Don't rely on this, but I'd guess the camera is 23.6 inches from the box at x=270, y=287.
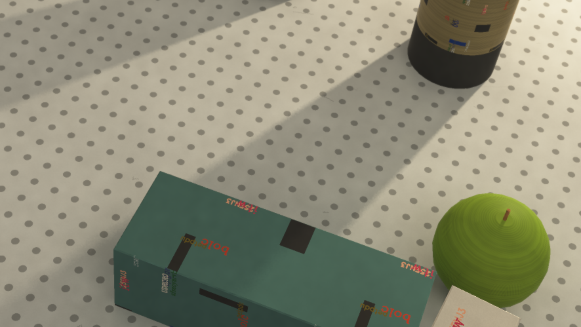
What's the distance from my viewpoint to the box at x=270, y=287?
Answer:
Around 26.2 inches.
